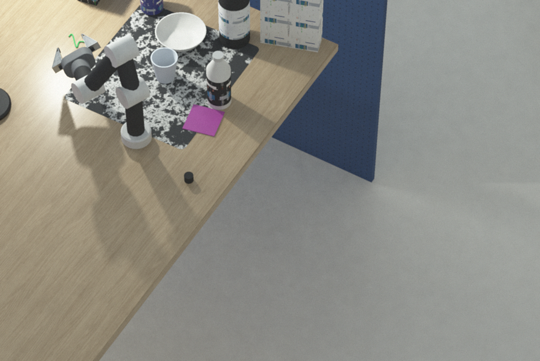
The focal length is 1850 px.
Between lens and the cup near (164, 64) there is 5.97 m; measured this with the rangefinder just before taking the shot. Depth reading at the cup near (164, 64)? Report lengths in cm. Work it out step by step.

Distance from the camera = 597.0 cm (as stated)
No estimate is needed, so the answer is 597.0 cm.
